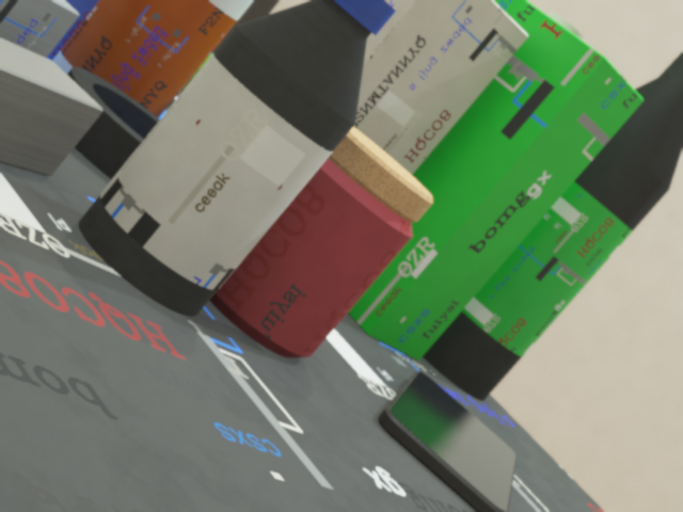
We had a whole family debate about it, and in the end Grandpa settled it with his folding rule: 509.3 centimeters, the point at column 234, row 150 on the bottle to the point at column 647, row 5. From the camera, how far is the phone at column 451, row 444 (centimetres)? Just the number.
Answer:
93.5
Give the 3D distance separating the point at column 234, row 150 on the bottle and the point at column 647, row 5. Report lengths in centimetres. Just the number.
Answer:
509.3
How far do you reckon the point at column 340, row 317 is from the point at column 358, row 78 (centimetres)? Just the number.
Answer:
17
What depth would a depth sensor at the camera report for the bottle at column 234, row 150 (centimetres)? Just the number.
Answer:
73.5
